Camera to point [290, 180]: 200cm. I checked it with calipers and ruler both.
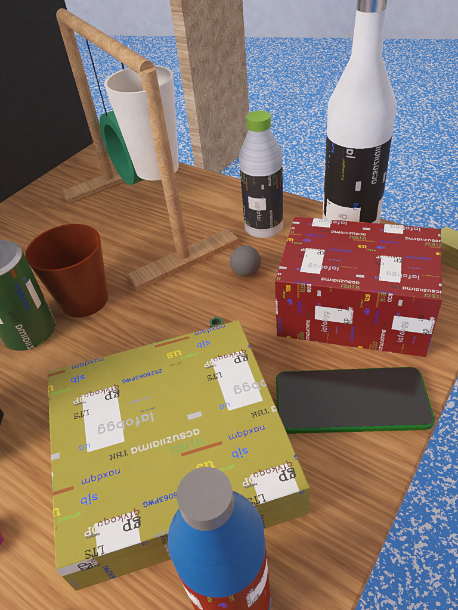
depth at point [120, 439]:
39.8cm
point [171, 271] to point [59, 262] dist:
12.2cm
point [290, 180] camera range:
200cm
